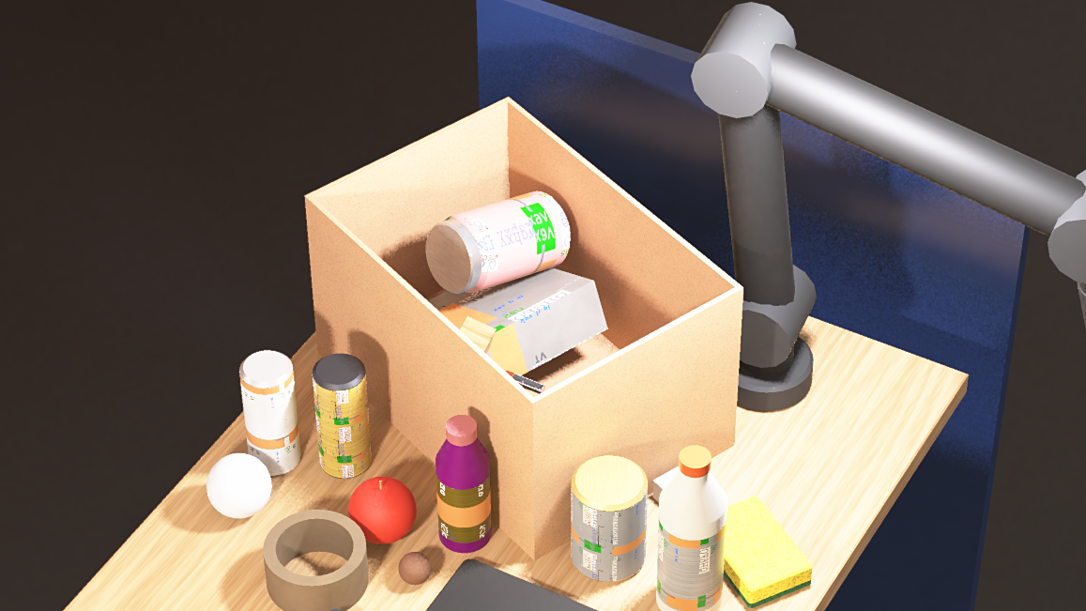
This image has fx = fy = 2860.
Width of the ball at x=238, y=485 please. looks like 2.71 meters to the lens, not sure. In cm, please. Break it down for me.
Depth ≈ 284.5 cm
Edge pixels: (206, 485), (270, 485)
Apparent size = 270 − 206 = 64 px
Real size = depth × apparent size / focal length = 284.5 × 64 / 2860 = 6.4 cm
